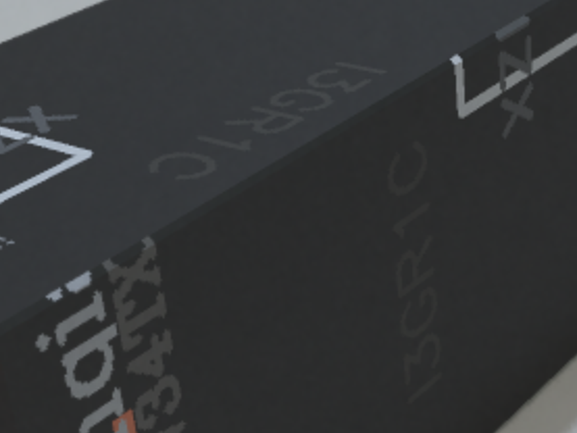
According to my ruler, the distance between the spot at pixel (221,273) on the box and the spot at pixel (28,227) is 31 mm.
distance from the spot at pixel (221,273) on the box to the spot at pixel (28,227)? 31 mm
